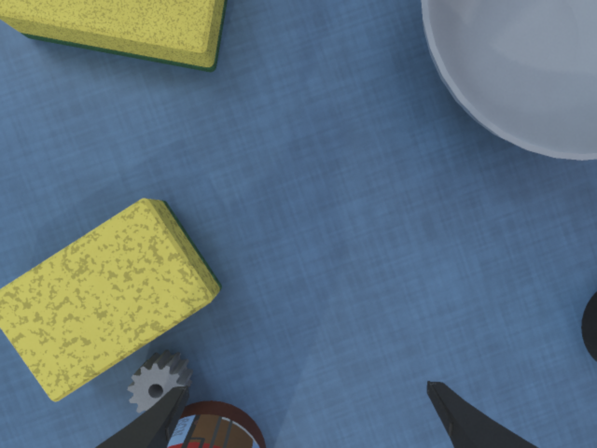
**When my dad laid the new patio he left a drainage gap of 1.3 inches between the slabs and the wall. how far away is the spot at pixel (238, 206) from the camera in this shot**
approx. 8.4 inches

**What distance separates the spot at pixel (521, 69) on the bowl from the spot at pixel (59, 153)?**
approx. 11 inches

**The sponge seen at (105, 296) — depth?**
approx. 7.2 inches

